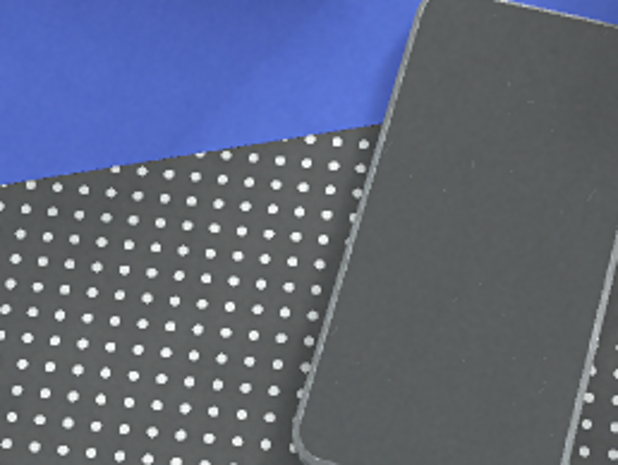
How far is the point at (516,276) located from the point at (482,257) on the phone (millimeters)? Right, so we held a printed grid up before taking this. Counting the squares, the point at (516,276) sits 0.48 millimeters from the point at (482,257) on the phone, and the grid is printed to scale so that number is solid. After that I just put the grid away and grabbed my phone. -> About 11 millimeters, going by the photo. Is 0.48 millimeters a typo?
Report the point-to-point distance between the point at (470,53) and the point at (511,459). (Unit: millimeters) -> 129 millimeters
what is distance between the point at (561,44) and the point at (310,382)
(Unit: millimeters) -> 132 millimeters
